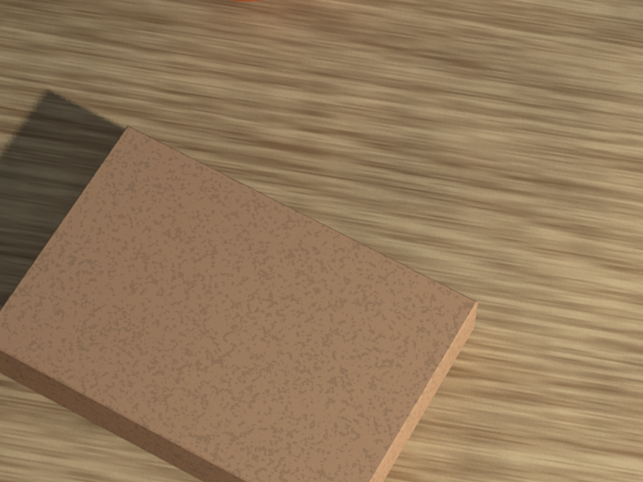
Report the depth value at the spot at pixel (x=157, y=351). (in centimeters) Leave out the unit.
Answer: 115
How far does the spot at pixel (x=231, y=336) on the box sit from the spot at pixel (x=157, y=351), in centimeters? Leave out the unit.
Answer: 3.5
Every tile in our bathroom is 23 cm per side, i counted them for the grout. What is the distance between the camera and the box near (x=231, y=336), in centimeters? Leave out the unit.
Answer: 115.4
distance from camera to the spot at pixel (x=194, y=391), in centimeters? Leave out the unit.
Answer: 114.1
